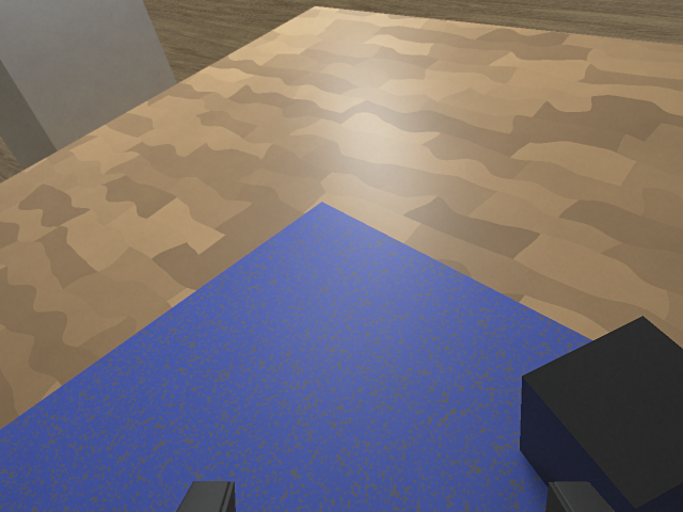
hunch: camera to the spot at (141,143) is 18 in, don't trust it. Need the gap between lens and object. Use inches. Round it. Around 16 in
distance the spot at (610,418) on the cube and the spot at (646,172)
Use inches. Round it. Around 7 in
